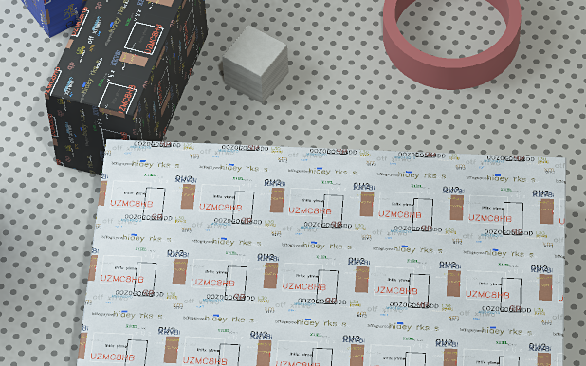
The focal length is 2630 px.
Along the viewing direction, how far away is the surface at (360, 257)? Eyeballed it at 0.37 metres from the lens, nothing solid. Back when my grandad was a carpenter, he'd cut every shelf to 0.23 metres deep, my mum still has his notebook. approx. 1.6 metres
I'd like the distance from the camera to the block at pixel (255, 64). approx. 1.72 metres
